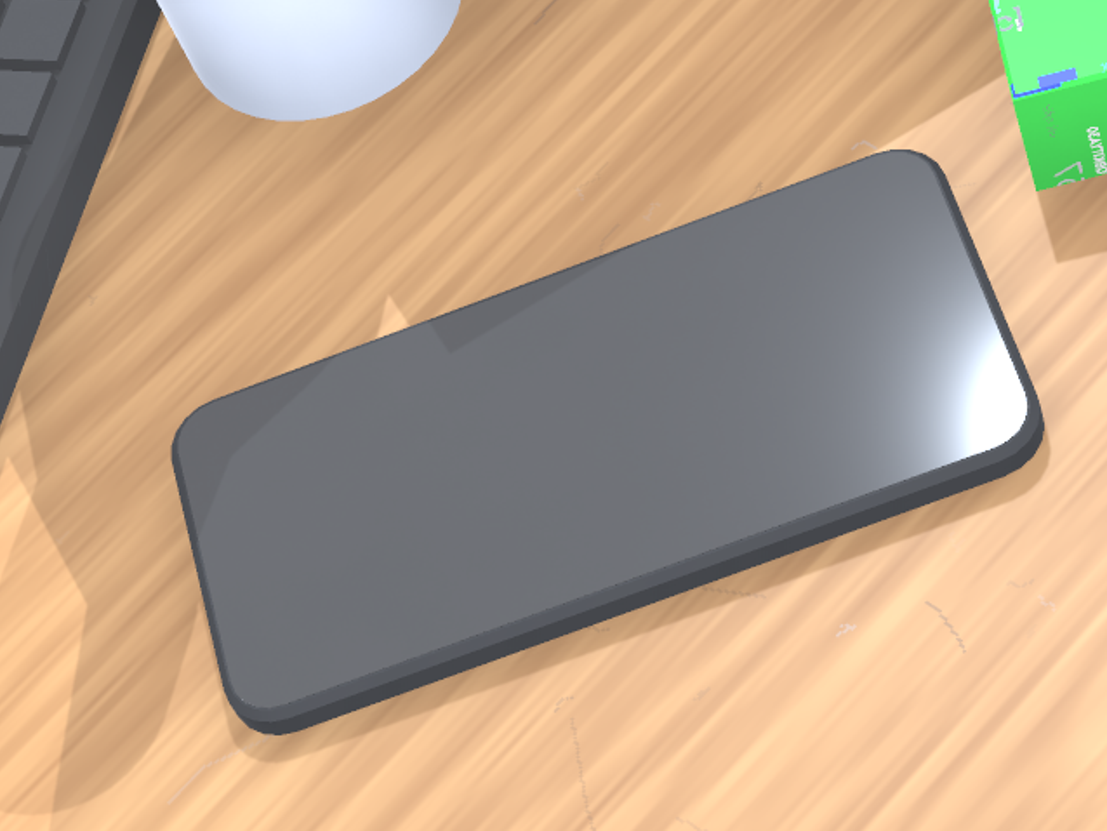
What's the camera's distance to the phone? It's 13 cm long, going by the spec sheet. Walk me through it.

Physical size ≈ 13.0 cm (from the question)
Endpoints: (199, 582), (994, 295)
Size in the image = sqrt((994 - 199)^2 + (582 - 295)^2) = 845 px
Focal length ≈ 3710 px
Distance from the camera = focal length * physical size / size in the image = 3710 * 13.0 / 845 = 57.1 cm
